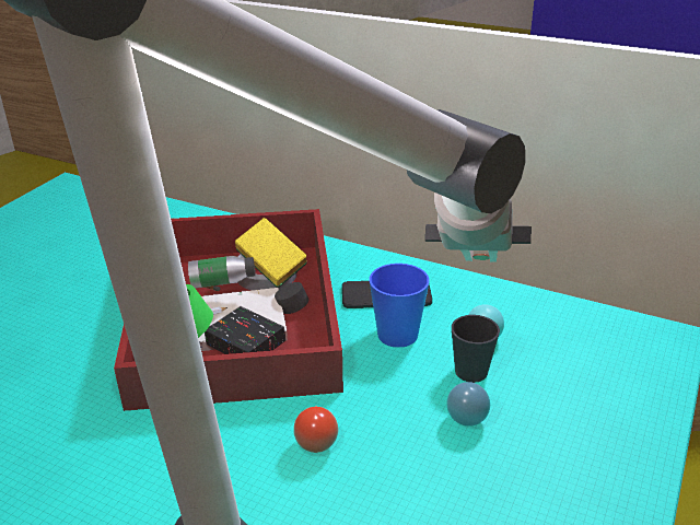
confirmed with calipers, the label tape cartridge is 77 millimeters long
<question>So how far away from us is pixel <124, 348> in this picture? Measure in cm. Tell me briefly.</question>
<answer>About 105.2 centimeters from the camera.</answer>
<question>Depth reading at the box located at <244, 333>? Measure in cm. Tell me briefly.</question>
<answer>112 centimeters or so.</answer>
